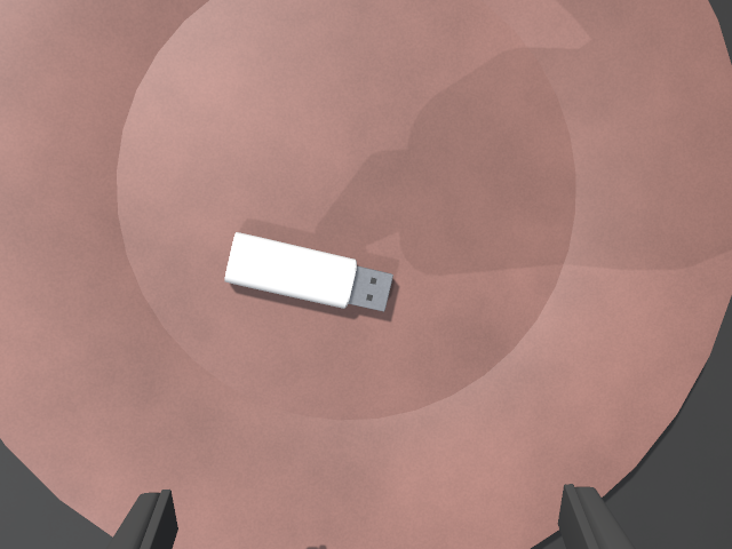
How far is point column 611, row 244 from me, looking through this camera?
Roughly 8.5 in
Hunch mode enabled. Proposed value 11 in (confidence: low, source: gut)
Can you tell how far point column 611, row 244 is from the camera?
Roughly 8.5 in
